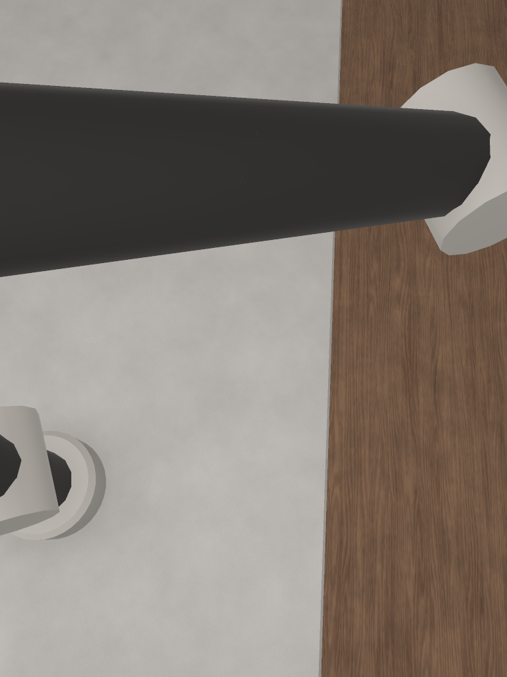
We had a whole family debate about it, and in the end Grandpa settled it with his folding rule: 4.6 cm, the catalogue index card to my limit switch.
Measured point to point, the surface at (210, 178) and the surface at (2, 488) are 21.7 cm apart.
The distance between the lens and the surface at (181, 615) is 37.4 cm.
